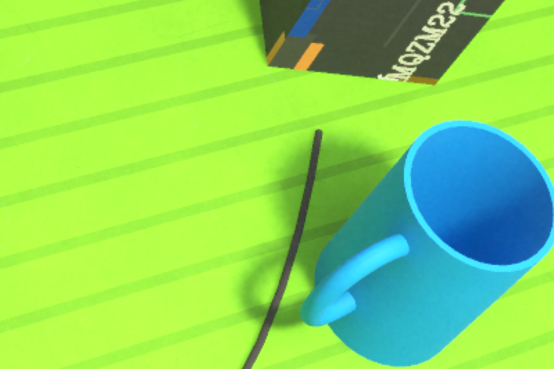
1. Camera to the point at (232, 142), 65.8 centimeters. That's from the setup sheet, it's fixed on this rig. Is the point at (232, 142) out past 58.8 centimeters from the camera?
yes
